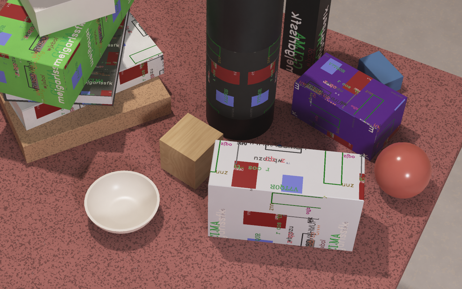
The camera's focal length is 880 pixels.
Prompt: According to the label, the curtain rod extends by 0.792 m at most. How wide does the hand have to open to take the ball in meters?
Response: 0.066m.

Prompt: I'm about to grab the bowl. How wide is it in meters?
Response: 0.086m.

